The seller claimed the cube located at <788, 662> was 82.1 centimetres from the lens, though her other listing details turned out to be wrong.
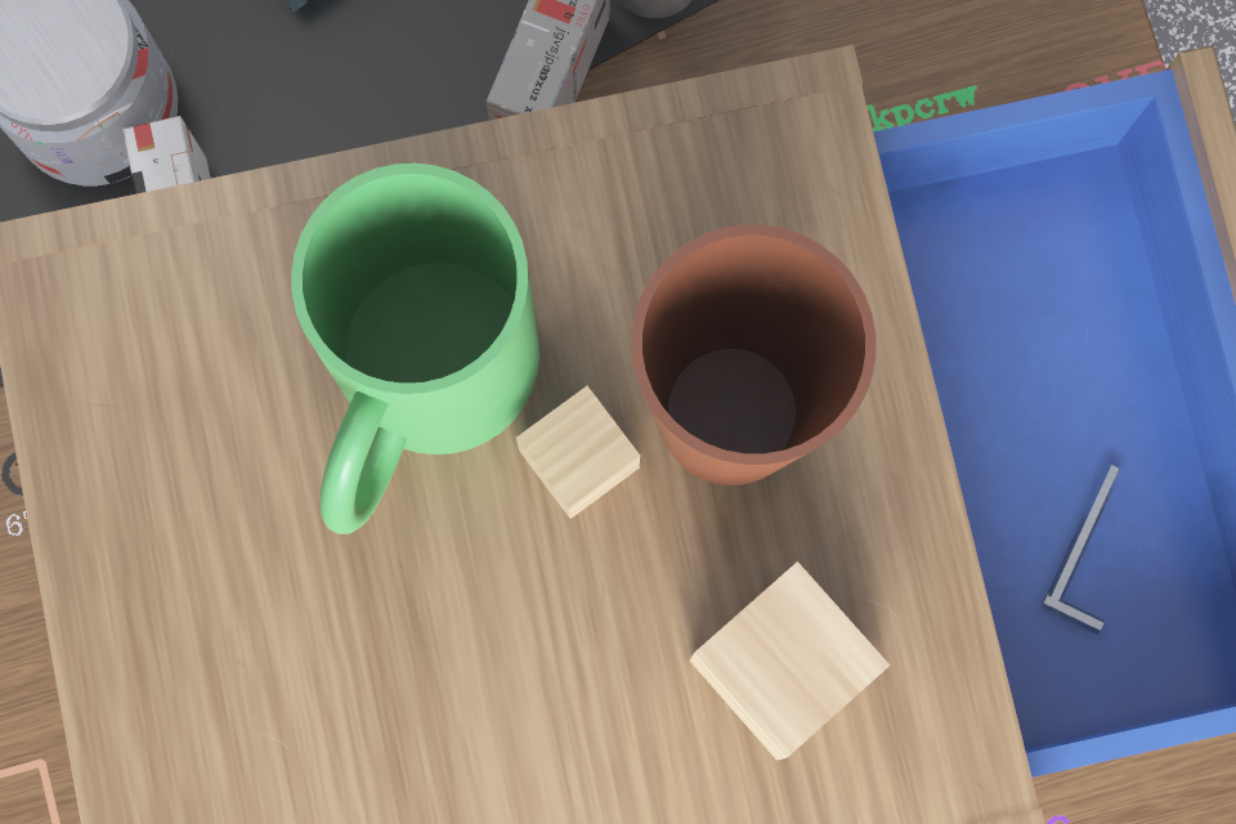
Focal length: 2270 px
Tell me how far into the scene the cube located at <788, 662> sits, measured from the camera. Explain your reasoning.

Real span: about 4.4 cm
Endpoints: (734, 710), (844, 613)
Span in the image = sqrt((844 - 734)^2 + (710 - 613)^2) = 147 px
Distance from the camera = focal length * real span / span in the image = 2270 * 4.4 / 147 = 67.9 cm
